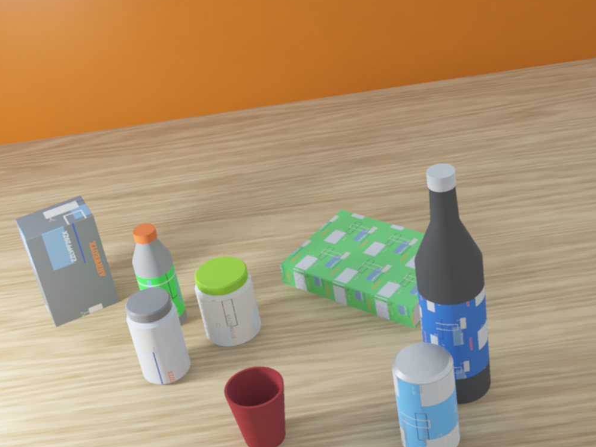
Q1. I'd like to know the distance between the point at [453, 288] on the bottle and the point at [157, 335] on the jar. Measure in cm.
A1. ~38.3 cm

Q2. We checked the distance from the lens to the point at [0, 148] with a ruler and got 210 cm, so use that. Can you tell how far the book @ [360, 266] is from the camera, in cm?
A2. ~152.7 cm

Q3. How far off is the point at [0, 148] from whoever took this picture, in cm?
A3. 210 cm

